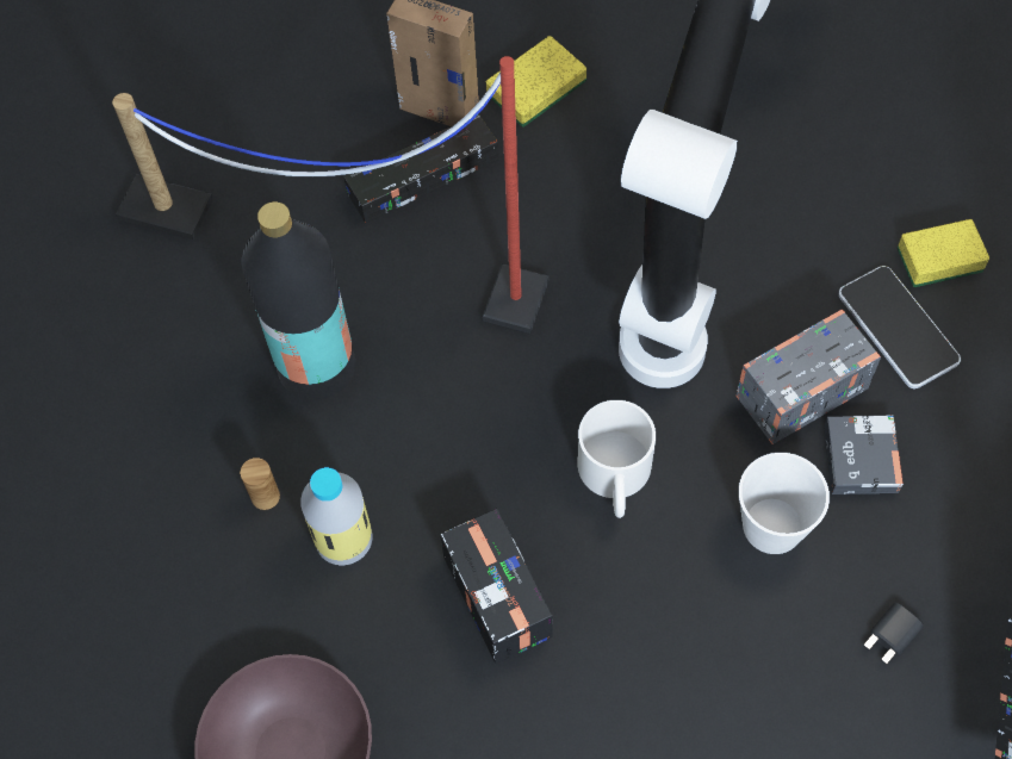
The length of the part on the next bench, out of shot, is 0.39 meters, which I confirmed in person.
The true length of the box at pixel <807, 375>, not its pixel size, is 0.15 meters.
